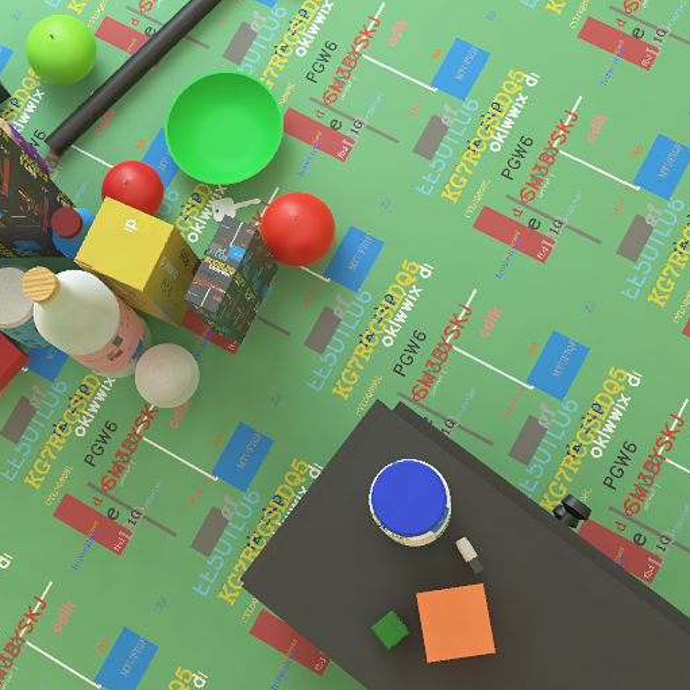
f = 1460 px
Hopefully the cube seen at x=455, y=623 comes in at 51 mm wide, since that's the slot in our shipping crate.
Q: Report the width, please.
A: about 52 mm
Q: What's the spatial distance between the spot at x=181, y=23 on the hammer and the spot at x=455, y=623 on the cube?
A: about 758 mm
